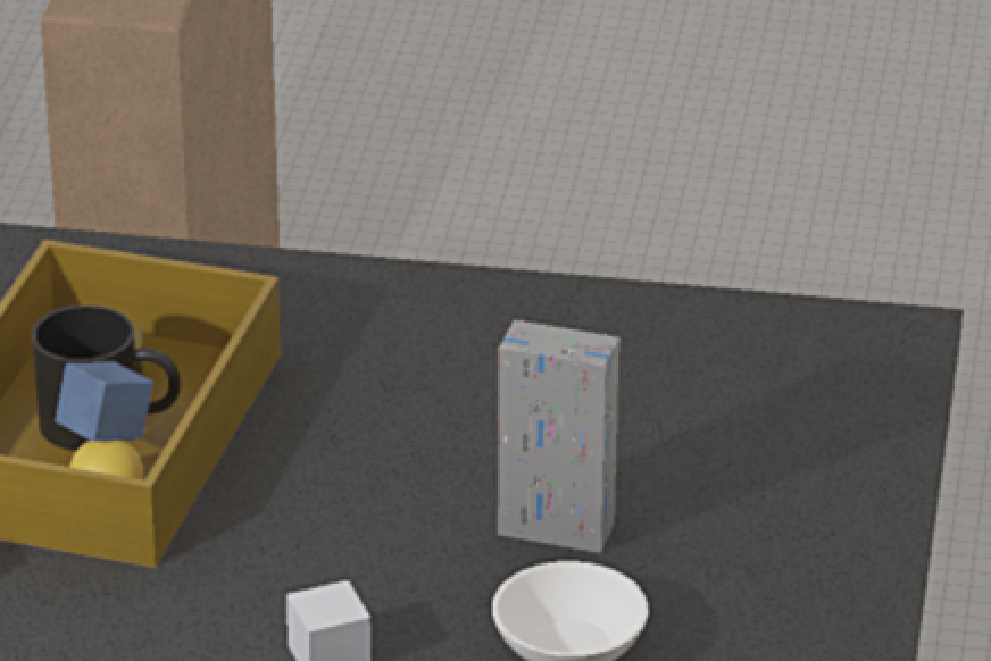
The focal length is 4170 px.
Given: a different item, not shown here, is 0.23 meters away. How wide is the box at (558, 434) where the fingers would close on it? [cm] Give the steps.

Distance ≈ 311.0 cm
Endpoints: (498, 434), (614, 437)
Apparent span = √((614 − 498)² + (437 − 434)²) = 116 px
Actual span = distance × apparent span ÷ focal length = 311.0 × 116 ÷ 4170 = 8.7 cm
